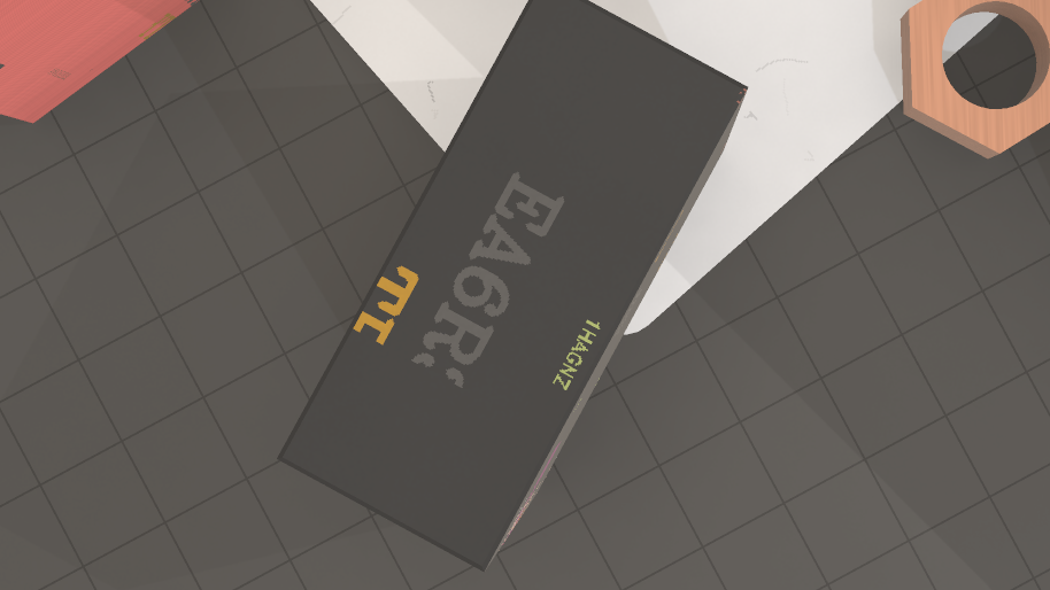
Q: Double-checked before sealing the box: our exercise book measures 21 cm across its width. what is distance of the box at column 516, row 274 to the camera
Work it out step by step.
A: True size ≈ 3.9 cm
Endpoints: (410, 217), (623, 333)
Size in pixels = sqrt((623 - 410)^2 + (333 - 217)^2) = 243 px
Focal length ≈ 2440 px
Distance from the camera = focal length * true size / size in pixels = 2440 * 3.9 / 243 = 39.2 cm
